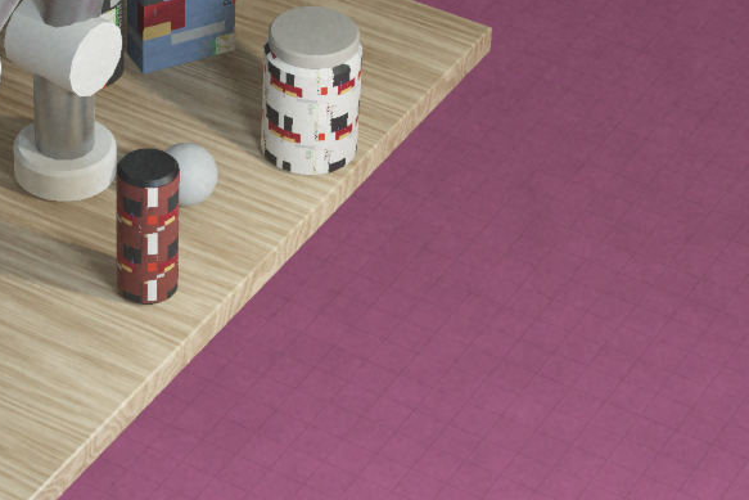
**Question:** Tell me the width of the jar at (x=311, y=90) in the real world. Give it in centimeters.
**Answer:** 8cm

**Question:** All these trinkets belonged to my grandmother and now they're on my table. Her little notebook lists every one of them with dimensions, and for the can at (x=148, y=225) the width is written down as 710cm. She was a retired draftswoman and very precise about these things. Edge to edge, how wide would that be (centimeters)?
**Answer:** It looks closer to 5cm, so I'd double-check that 710cm.

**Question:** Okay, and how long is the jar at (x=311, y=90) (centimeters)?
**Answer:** 15cm

